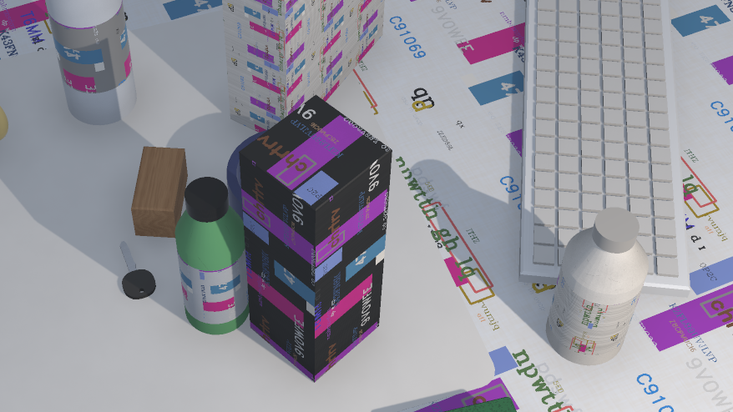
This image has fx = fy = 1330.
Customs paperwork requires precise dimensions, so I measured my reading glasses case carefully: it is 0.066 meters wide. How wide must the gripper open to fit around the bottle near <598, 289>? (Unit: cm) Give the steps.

Distance ≈ 93.4 cm
Opposite edges: (559, 272), (638, 299)
Size in the image = √((638 − 559)² + (299 − 272)²) = 83 px
Actual size = distance × size in the image / focal length = 93.4 × 83 / 1330 = 5.8 cm
